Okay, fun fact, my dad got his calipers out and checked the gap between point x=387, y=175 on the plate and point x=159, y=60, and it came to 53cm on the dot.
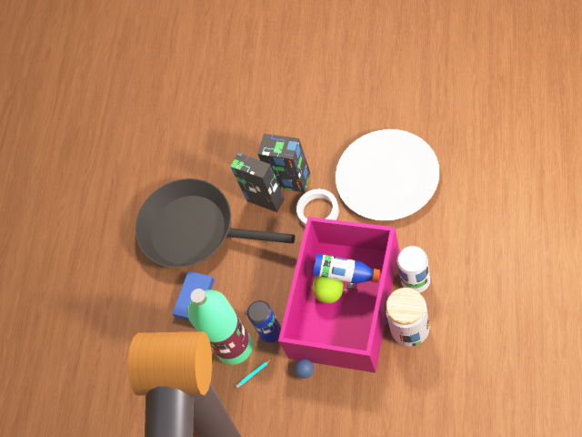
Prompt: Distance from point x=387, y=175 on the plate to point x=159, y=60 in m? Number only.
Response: 0.53

